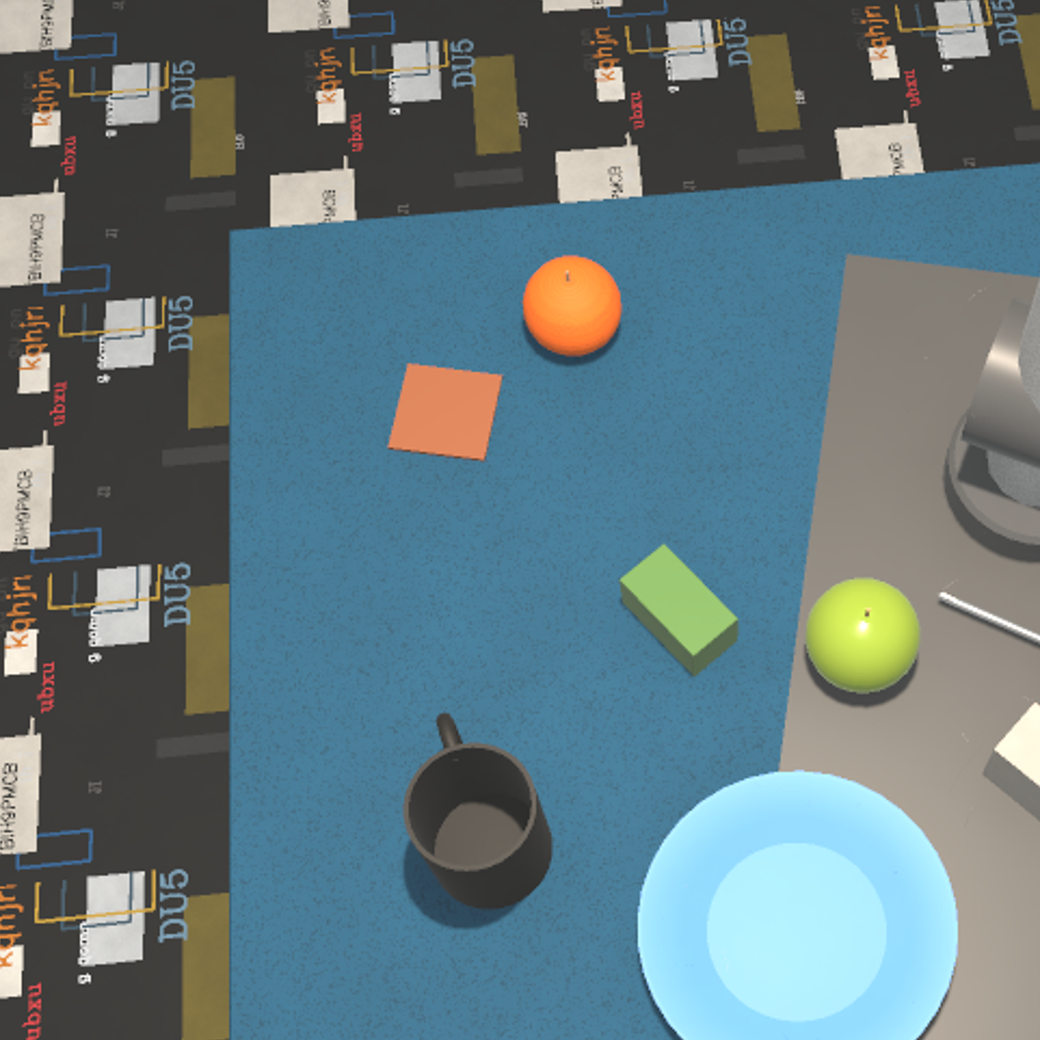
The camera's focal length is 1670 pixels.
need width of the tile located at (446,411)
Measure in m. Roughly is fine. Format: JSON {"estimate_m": 0.07}
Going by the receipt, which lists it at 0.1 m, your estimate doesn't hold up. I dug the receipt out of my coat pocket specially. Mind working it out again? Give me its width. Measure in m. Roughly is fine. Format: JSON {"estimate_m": 0.1}
